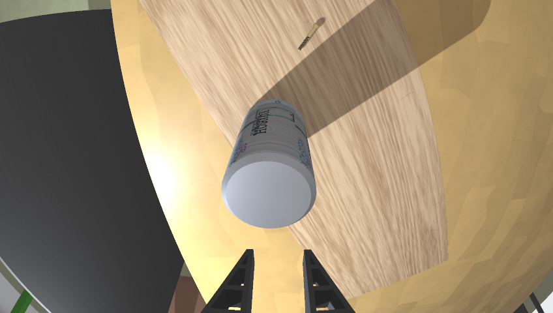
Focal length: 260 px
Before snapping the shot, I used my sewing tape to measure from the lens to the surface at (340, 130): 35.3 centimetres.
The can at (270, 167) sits 20.5 centimetres from the camera.
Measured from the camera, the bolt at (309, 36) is 28.7 centimetres away.
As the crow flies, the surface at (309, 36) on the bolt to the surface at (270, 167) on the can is 17.8 centimetres.
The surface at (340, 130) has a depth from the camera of 35.3 centimetres.
